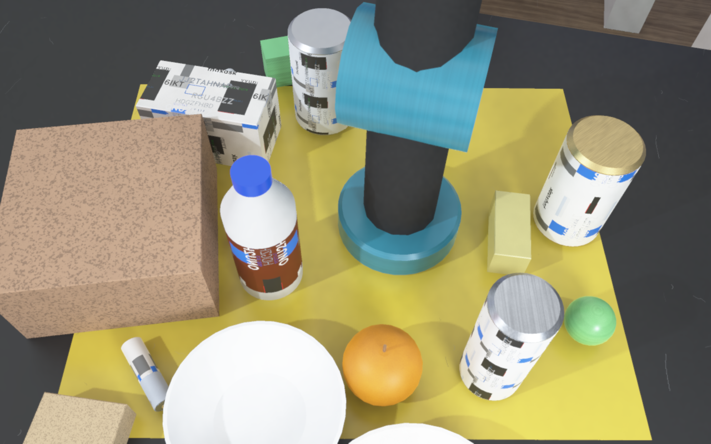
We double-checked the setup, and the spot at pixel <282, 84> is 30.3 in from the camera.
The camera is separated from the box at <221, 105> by 25.5 in.
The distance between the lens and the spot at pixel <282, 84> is 30.3 in.
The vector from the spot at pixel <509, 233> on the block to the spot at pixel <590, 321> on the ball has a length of 4.4 in.
